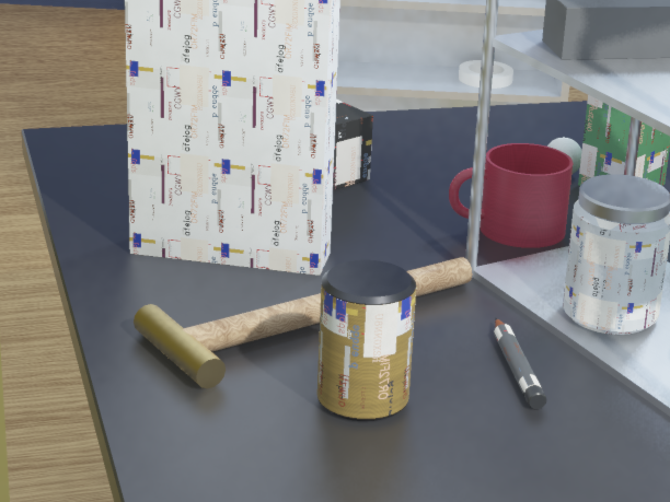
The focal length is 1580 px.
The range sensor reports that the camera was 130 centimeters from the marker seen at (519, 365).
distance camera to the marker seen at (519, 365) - 130 centimeters.
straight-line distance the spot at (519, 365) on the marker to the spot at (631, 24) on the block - 31 centimeters.
